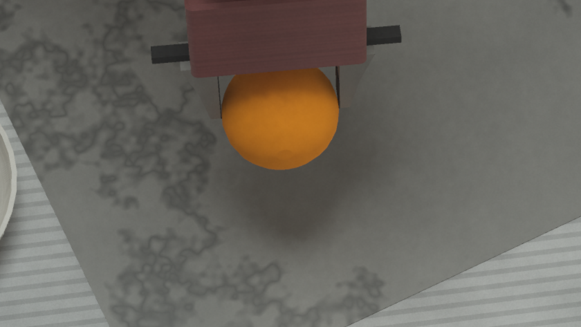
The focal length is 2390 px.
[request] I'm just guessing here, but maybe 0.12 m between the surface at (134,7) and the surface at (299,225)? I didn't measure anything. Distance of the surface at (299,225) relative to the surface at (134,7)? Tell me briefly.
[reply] Straight line: 0.18 m.
